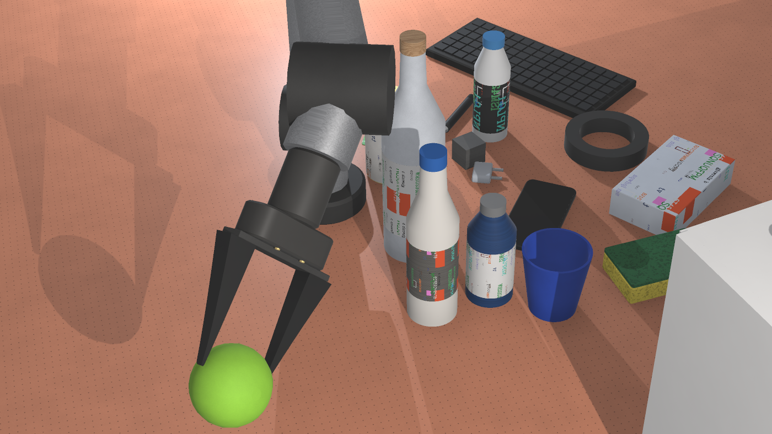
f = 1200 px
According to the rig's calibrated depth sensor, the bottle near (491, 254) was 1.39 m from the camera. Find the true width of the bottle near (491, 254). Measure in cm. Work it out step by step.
Depth = 139.0 cm (as stated)
Edges: (466, 249), (515, 251)
Apparent span = sqrt((515 - 466)**2 + (251 - 249)**2) = 49 px
Real span = depth * apparent span / focal length = 139.0 * 49 / 1200 = 5.7 cm
